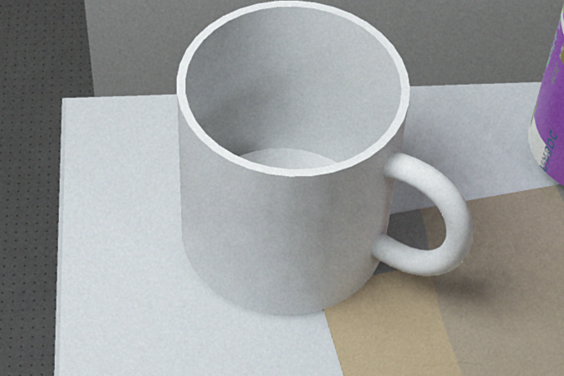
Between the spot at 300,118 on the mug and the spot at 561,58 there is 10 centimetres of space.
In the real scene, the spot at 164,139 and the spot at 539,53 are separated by 47 centimetres, point to point.
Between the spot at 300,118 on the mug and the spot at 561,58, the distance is 10 centimetres.
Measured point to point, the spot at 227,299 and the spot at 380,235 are 6 centimetres apart.
